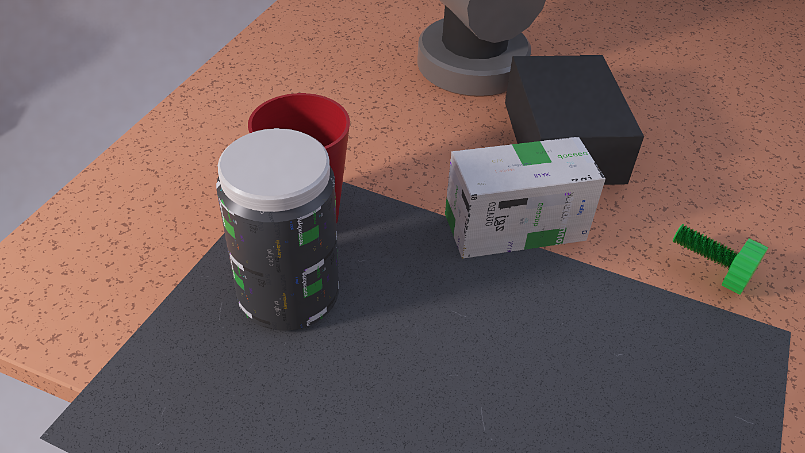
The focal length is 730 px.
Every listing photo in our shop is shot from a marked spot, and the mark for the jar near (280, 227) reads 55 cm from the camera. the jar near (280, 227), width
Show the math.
Distance from the camera: about 55.0 cm (your figure)
Edges: (226, 239), (336, 218)
Apparent size = sqrt((336 - 226)^2 + (239 - 218)^2) = 112 px
Actual size = distance from the camera * apparent size / focal length = 55.0 * 112 / 730 = 8.4 cm
